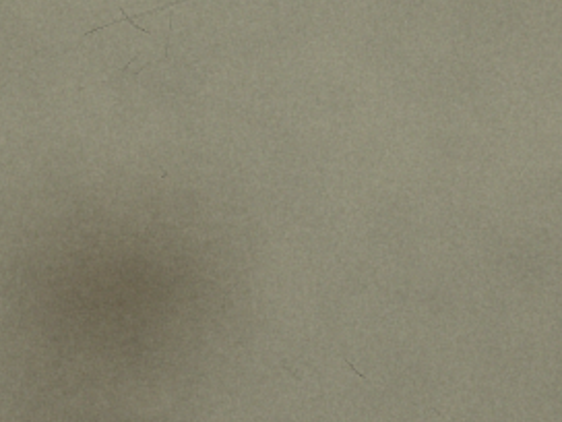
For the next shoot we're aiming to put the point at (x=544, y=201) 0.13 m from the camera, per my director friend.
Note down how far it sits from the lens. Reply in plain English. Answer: Somewhere near 0.158 m.
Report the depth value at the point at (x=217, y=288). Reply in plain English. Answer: About 0.153 m.
